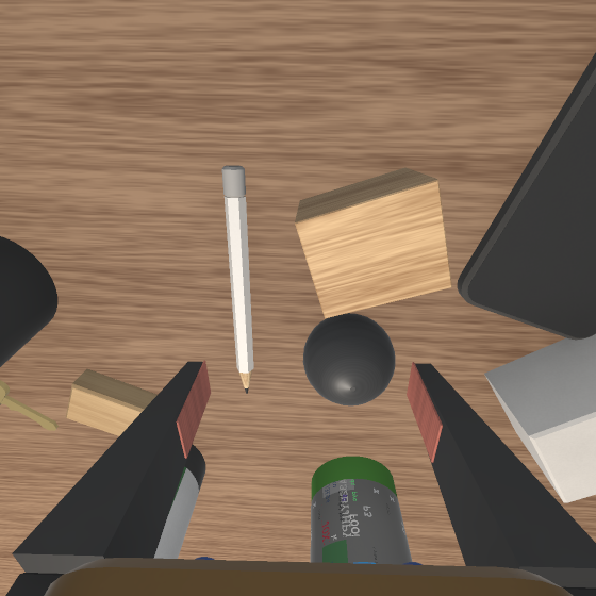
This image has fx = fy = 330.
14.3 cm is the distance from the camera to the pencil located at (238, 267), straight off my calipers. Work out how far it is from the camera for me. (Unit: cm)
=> 14.3
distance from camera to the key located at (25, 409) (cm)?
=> 19.4
